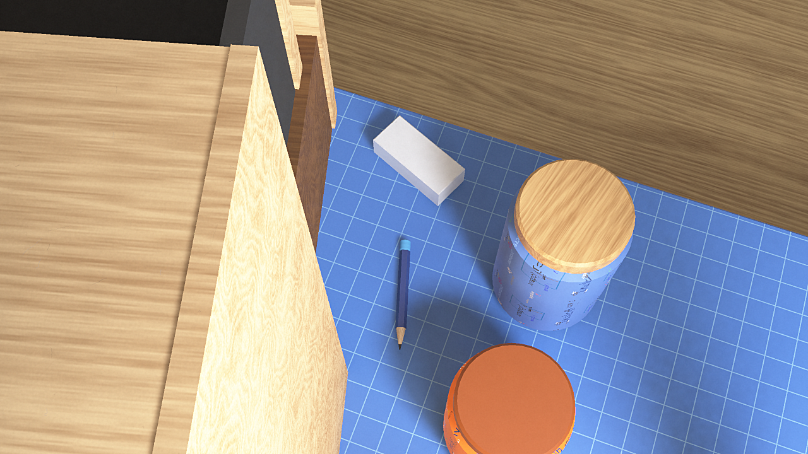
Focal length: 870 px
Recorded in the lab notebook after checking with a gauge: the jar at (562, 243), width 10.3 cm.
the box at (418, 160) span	9.9 cm
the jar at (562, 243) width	10.3 cm
